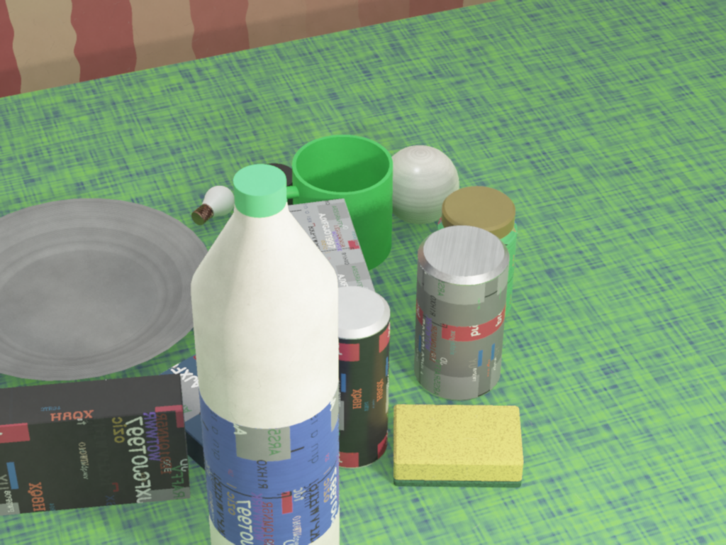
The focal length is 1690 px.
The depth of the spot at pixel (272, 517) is 1.08 metres.
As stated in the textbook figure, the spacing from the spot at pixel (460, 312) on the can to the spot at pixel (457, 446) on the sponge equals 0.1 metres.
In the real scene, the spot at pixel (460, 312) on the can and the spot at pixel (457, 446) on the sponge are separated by 0.1 metres, point to point.
